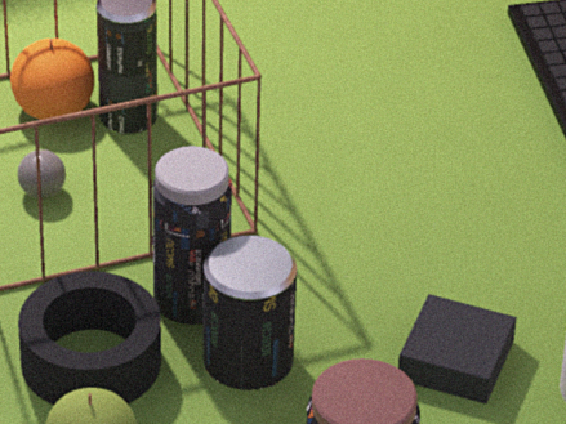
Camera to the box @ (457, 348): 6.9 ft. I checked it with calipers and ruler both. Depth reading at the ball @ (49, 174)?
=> 7.4 ft
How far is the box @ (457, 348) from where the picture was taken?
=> 6.9 ft
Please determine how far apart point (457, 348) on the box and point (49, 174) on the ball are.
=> 1.3 ft
